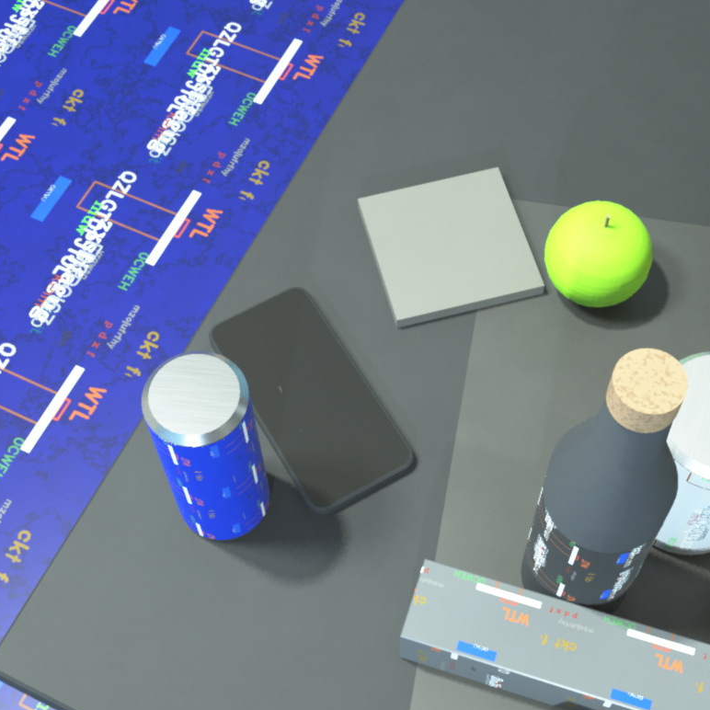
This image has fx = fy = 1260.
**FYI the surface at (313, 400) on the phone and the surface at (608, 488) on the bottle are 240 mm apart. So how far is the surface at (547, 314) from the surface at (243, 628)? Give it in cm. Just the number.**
26.5

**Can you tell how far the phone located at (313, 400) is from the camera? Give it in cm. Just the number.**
74

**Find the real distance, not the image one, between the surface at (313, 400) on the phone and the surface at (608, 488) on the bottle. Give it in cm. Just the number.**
24

